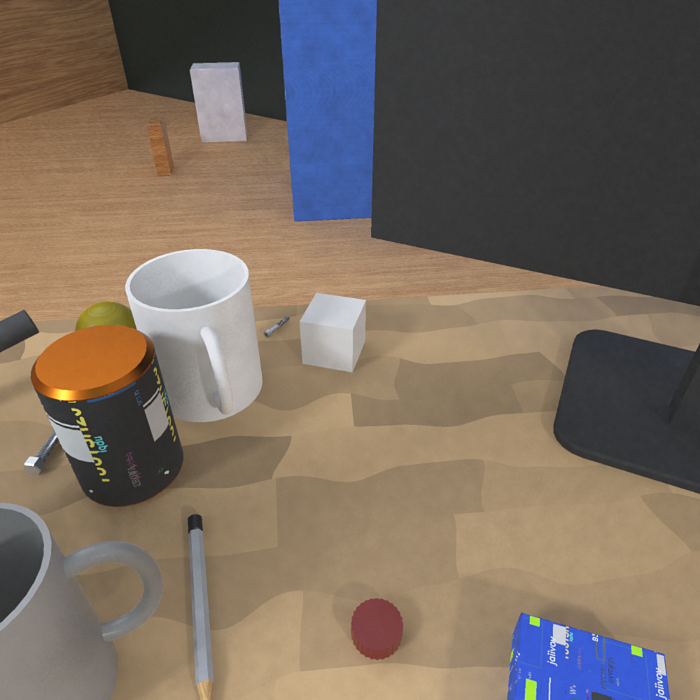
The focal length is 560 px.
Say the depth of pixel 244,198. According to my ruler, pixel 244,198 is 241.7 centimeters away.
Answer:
241.7 centimeters.
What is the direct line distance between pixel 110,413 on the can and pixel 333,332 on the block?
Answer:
20.4 centimeters.
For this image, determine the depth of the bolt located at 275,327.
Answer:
55.3 centimeters.
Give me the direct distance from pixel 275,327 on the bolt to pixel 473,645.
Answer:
33.5 centimeters.
